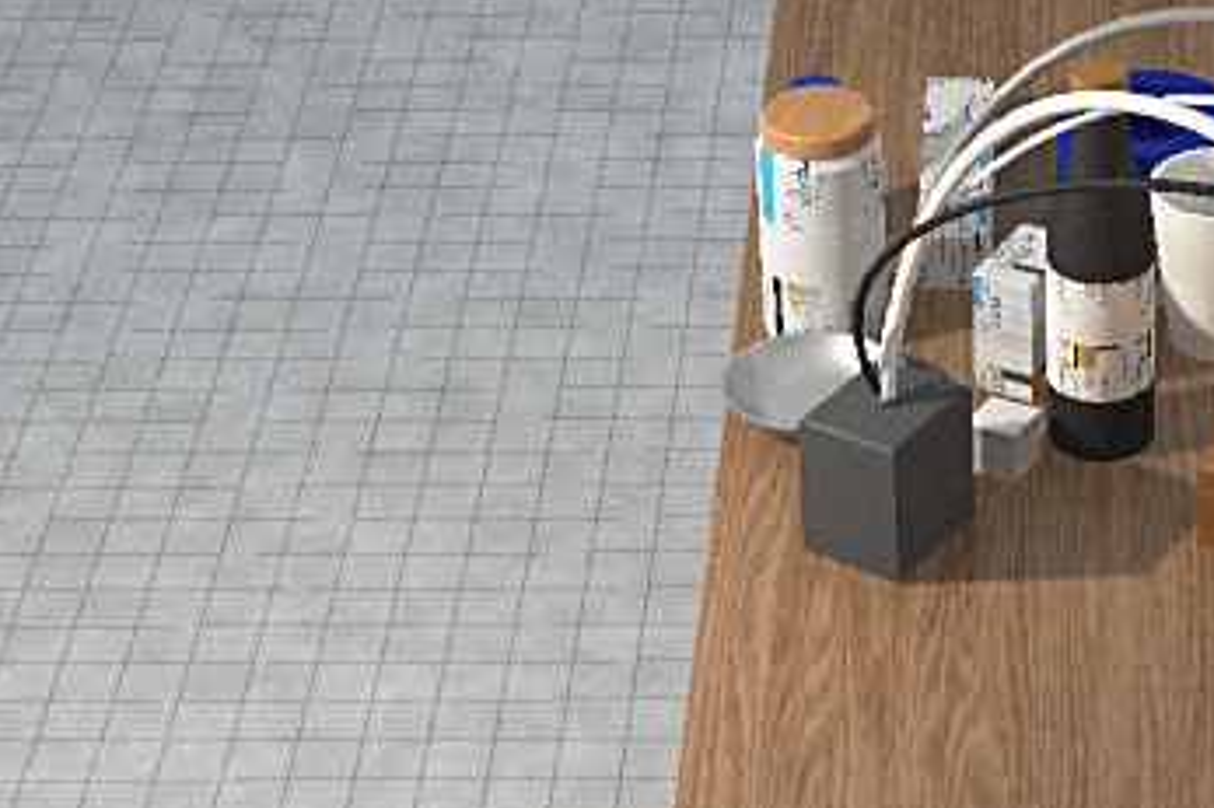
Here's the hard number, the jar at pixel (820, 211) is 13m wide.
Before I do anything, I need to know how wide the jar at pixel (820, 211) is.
About 0.07m, going by the photo. Is 13m a typo?
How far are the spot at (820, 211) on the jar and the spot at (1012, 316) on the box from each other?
0.13m
